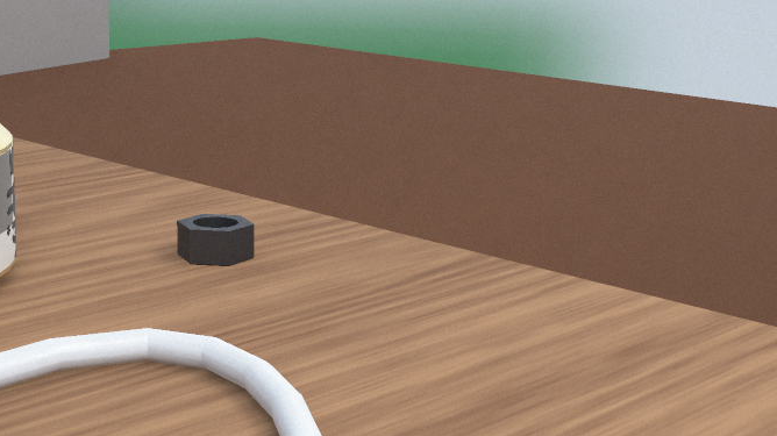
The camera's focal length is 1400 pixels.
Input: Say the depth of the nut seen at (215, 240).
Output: About 323 mm
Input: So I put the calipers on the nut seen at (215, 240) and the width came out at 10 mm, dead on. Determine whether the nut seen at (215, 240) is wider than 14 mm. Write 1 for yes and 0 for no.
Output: 0
